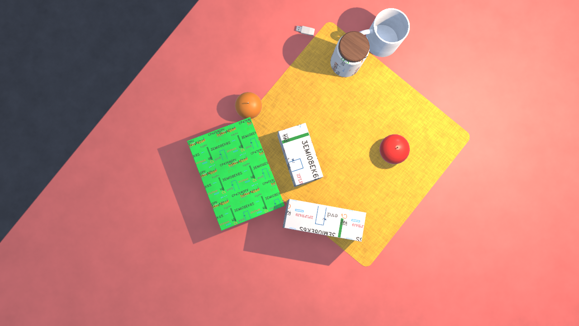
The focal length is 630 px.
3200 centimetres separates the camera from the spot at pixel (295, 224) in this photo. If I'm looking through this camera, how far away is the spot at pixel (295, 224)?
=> Roughly 133 centimetres. The 3200 centimetres figure must have the wrong number or unit.
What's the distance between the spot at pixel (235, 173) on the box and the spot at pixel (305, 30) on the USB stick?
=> 37 centimetres
